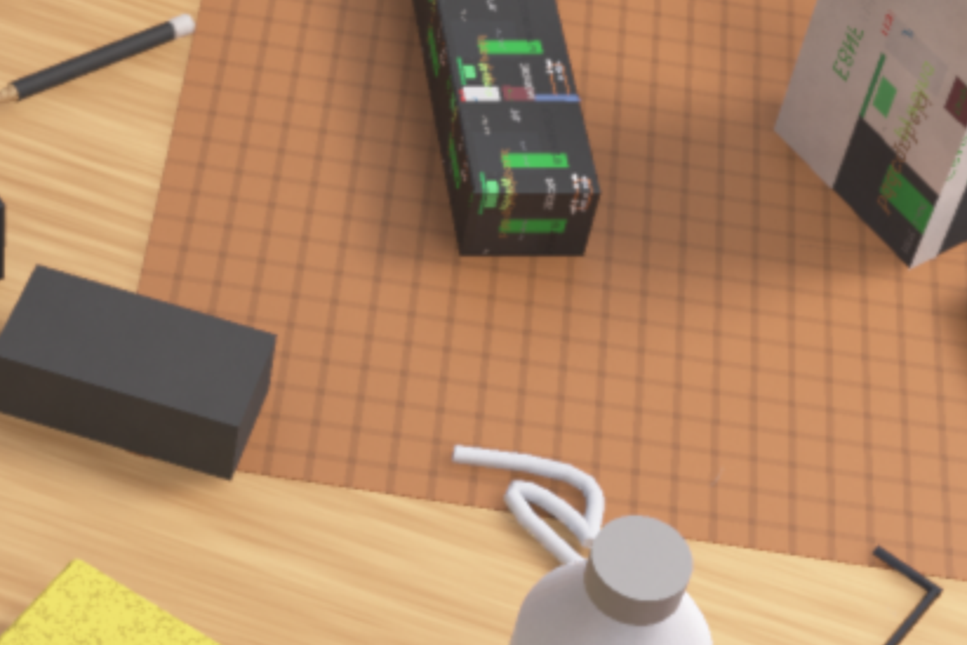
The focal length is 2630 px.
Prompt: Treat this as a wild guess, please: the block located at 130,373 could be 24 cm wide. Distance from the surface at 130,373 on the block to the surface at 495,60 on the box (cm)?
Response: 21.3

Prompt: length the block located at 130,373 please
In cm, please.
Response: 9.3

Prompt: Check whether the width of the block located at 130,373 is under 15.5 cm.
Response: Yes

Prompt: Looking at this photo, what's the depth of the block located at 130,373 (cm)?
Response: 90.8

